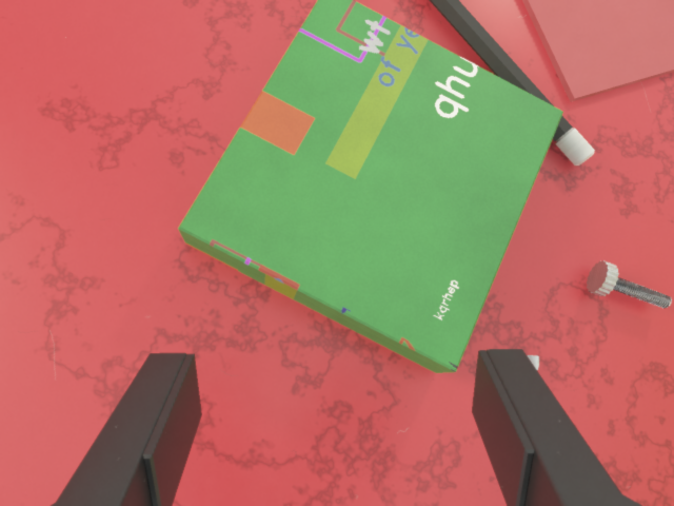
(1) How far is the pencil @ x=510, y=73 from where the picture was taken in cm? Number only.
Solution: 24.1
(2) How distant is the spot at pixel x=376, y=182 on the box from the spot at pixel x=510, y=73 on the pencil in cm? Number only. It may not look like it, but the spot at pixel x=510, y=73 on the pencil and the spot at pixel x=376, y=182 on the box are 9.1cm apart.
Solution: 9.1
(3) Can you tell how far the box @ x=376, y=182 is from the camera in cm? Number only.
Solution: 20.4
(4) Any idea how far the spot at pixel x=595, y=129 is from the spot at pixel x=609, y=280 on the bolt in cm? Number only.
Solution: 7.7
